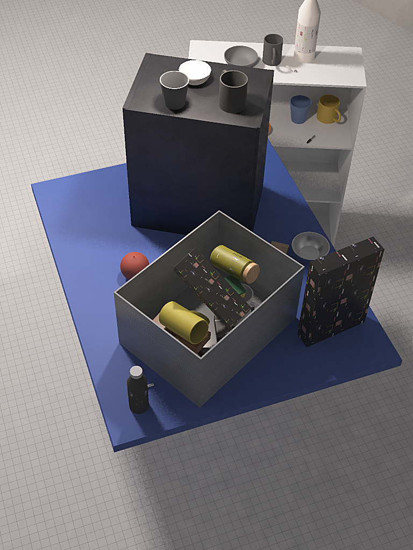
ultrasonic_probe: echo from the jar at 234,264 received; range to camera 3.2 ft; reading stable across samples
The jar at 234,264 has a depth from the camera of 3.2 ft.
